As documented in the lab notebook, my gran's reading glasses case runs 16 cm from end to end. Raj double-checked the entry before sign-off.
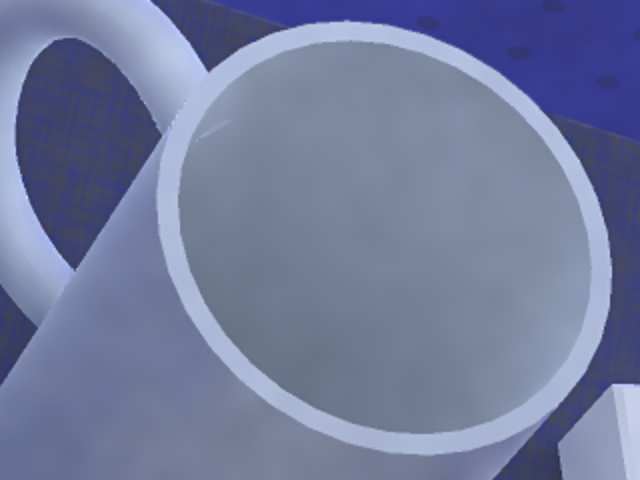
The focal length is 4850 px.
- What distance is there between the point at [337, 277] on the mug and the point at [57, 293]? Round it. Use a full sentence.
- Between the point at [337, 277] on the mug and the point at [57, 293], the distance is 4 cm.
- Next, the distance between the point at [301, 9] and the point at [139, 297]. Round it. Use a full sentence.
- Measured point to point, the point at [301, 9] and the point at [139, 297] are 77 cm apart.
